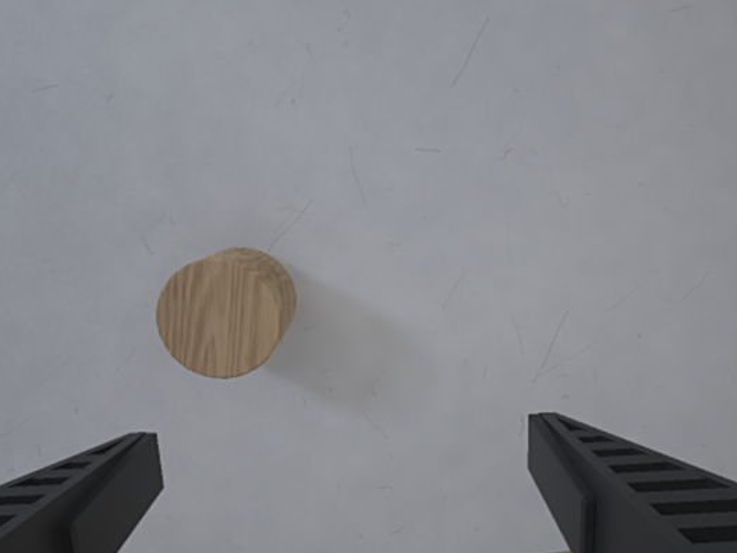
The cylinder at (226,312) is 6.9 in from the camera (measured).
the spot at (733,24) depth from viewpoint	7.2 in
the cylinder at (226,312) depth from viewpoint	6.9 in
